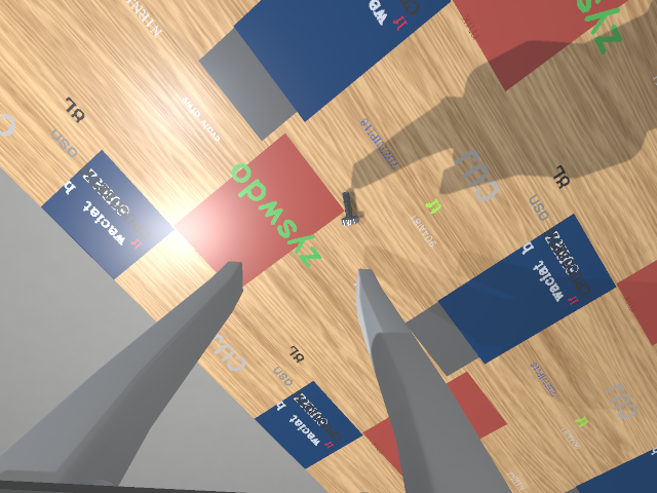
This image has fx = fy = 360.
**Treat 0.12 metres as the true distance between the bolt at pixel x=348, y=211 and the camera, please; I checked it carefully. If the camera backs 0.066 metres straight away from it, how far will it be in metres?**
Going by the figure you gave, it's 0.186 metres.

